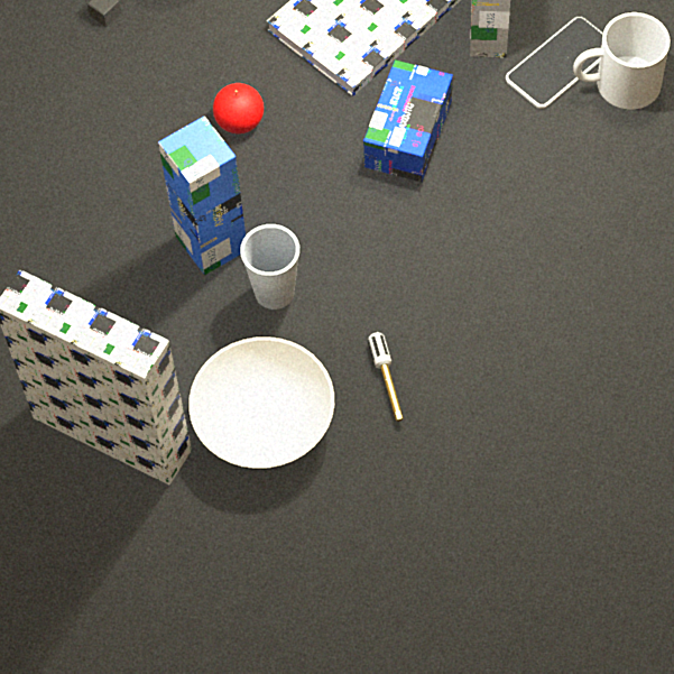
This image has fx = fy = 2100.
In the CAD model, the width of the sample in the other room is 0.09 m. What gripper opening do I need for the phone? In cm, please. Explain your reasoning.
Distance ≈ 279.8 cm
Edges: (542, 43), (575, 82)
Span in pixels = √((575 − 542)² + (82 − 43)²) = 51 px
Physical span = distance × span in pixels ÷ focal length = 279.8 × 51 ÷ 2100 = 6.8 cm
